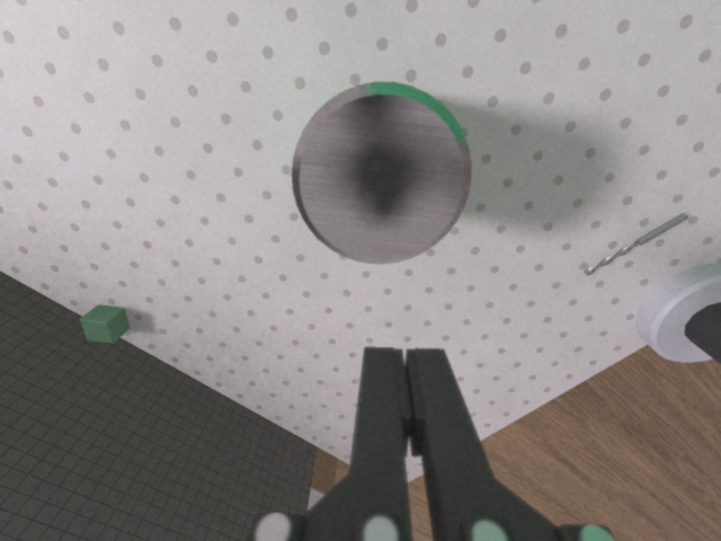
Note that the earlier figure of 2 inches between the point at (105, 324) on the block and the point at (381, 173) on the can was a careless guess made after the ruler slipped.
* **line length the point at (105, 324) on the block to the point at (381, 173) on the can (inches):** 11.1
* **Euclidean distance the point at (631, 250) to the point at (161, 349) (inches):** 16.7
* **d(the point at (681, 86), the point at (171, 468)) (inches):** 26.3
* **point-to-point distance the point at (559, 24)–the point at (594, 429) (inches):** 79.8
